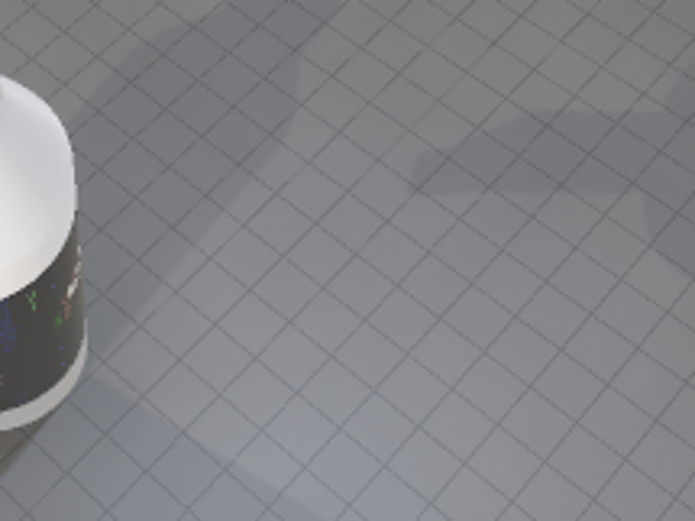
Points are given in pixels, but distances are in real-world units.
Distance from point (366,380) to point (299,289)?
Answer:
Just about 34 mm.
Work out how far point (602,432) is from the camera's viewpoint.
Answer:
Looks like 371 mm.
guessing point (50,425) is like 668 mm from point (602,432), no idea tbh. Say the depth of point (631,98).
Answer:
Around 428 mm.
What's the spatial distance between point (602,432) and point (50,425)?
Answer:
157 mm or so.
